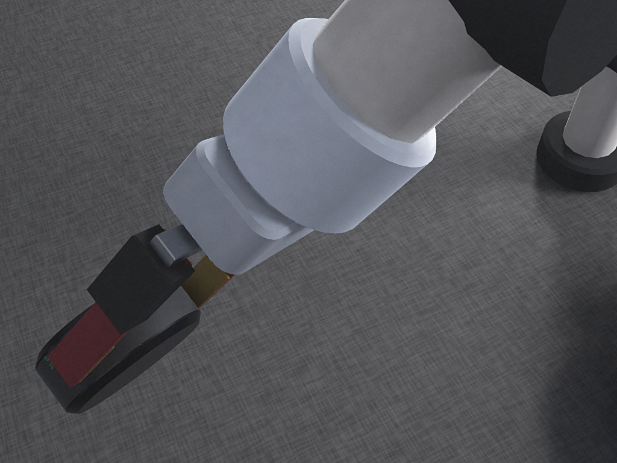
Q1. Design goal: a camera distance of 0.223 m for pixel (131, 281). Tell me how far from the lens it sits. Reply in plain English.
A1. It's roughly 0.266 m from the lens.

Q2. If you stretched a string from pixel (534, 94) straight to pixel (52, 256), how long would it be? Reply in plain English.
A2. Around 0.564 m.

